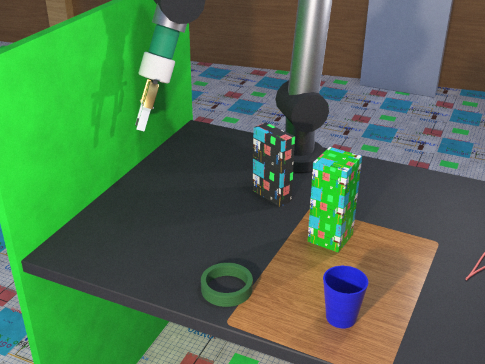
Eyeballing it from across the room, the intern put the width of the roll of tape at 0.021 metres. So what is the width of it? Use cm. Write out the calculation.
Distance ≈ 112.6 cm
Opposite edges: (201, 284), (252, 284)
Apparent size = 252 − 201 = 51 px
Focal length ≈ 630 px
Actual size = distance × apparent size / focal length = 112.6 × 51 / 630 = 9.1 cm
